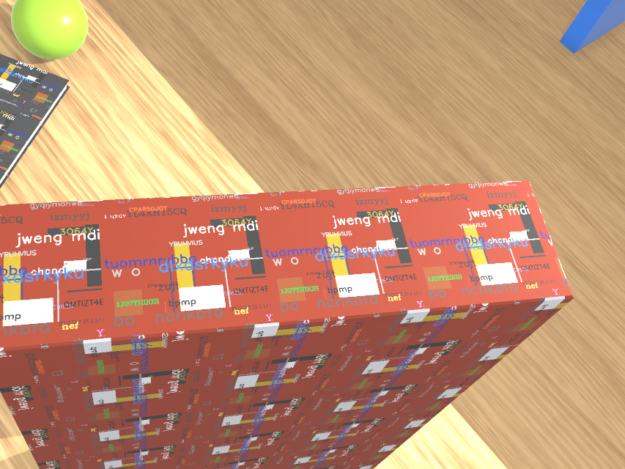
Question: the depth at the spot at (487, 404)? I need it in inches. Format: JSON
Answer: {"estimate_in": 62}

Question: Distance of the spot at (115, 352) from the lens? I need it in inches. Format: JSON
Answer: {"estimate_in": 9.2}

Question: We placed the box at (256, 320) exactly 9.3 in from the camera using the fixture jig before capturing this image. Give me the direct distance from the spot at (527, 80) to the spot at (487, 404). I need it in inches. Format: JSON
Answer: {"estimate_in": 38.6}

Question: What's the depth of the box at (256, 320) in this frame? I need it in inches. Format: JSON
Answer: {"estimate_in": 9.3}

